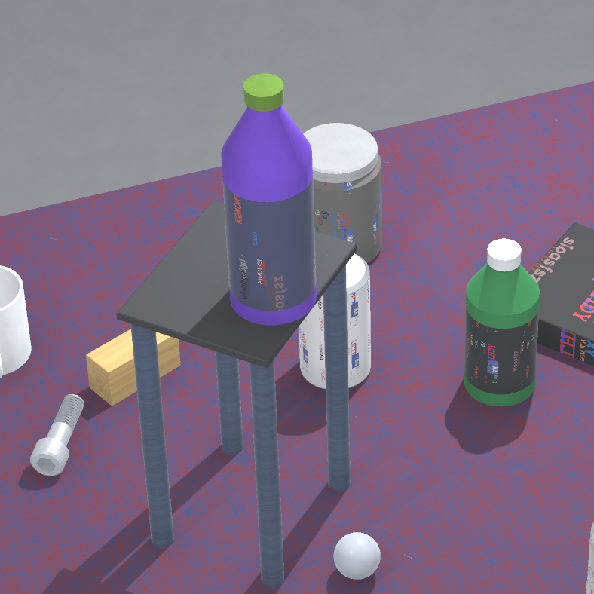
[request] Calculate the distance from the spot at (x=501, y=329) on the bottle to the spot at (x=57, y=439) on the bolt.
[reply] roughly 0.41m
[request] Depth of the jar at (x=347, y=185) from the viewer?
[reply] roughly 2.34m
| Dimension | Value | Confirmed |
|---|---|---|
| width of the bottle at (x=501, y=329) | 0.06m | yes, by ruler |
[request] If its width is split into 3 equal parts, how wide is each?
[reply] 0.02m
